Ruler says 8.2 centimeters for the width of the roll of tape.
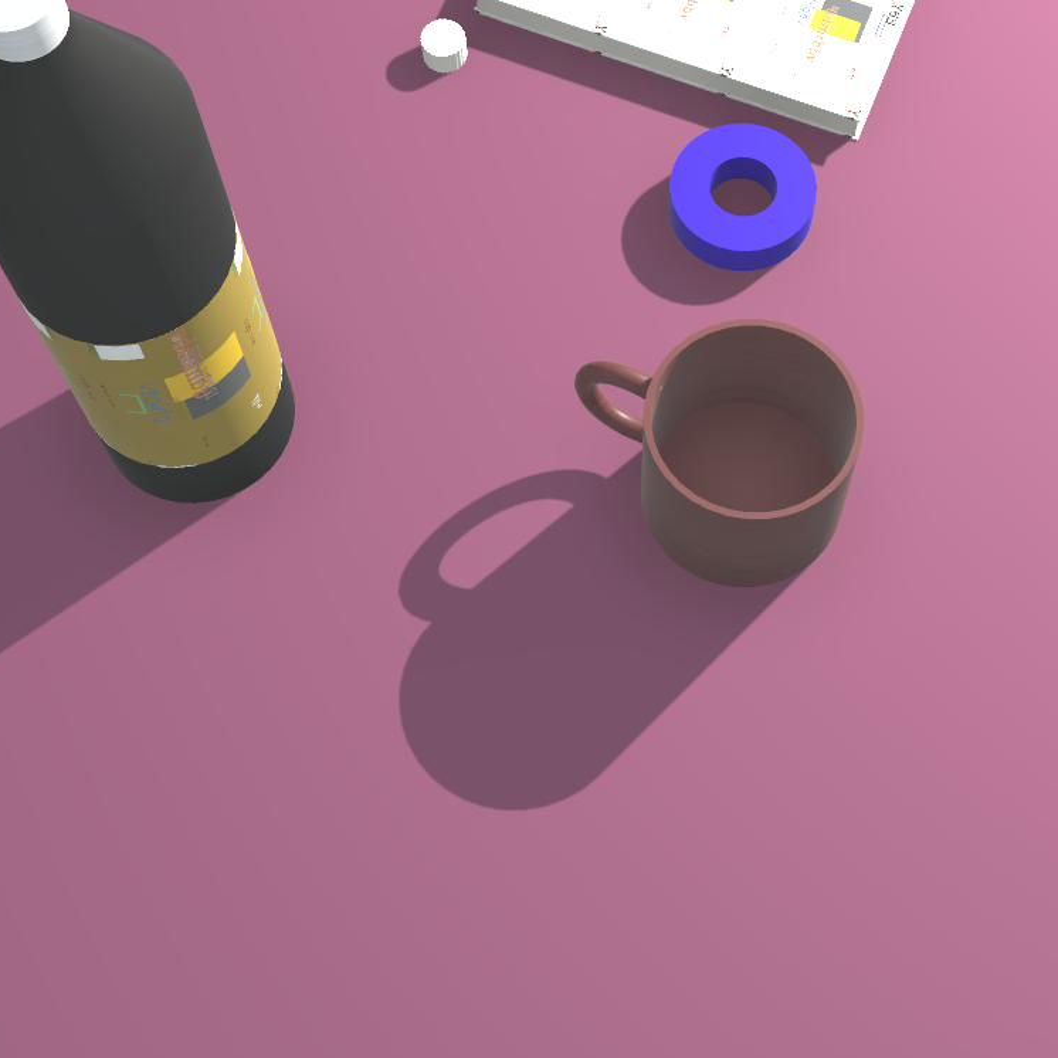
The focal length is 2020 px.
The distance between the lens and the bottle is 83.9 centimeters.
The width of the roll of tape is 8.2 centimeters.
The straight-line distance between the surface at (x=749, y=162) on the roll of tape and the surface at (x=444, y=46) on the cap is 19.2 centimeters.
